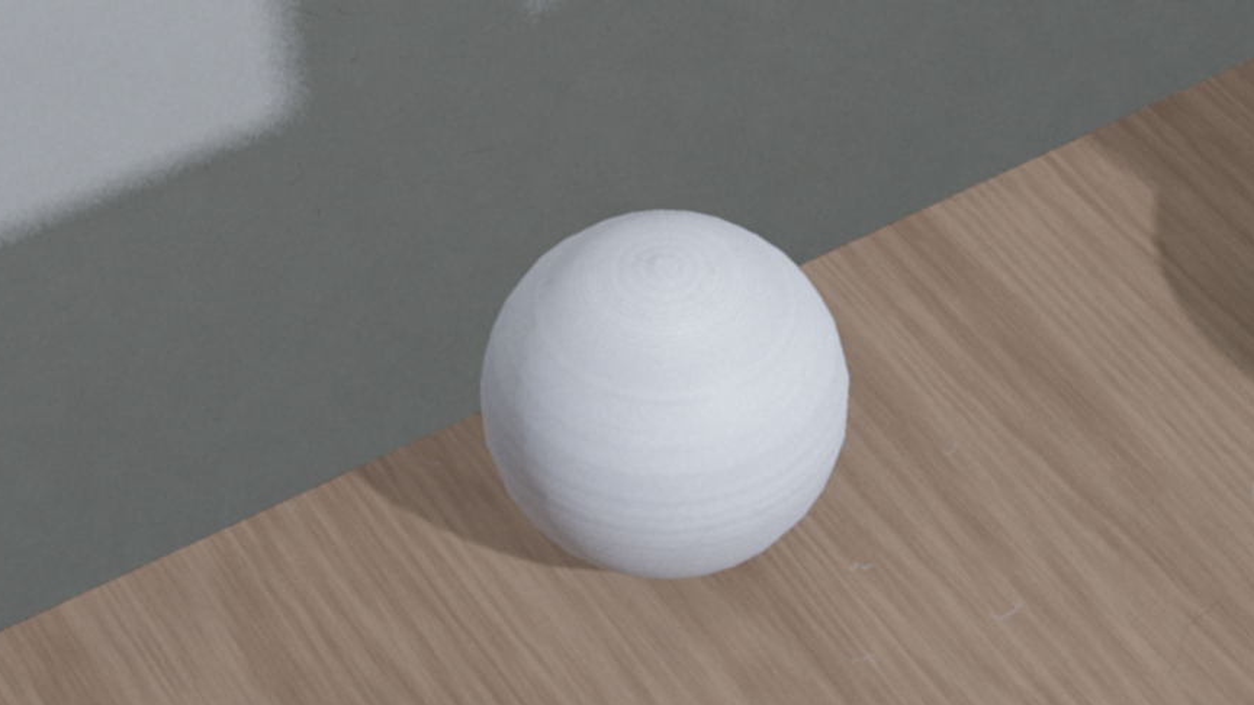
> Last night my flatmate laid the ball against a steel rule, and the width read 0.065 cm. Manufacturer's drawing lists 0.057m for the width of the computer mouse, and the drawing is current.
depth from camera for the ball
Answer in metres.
0.525m
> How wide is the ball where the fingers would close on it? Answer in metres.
0.065 cm can't be right. It looks like about 0.065m.
